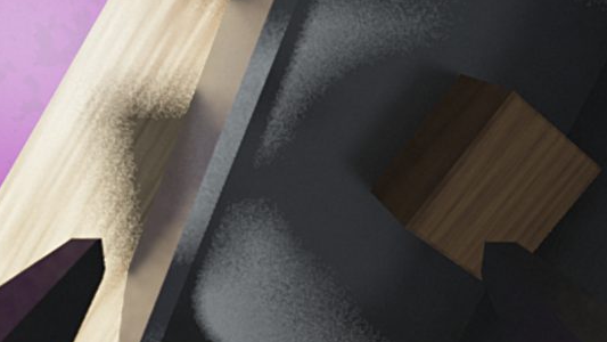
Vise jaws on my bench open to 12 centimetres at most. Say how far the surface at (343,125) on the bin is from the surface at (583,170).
6 centimetres

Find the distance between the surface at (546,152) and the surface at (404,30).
4 centimetres

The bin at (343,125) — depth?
15 centimetres

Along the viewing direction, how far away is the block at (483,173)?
13 centimetres

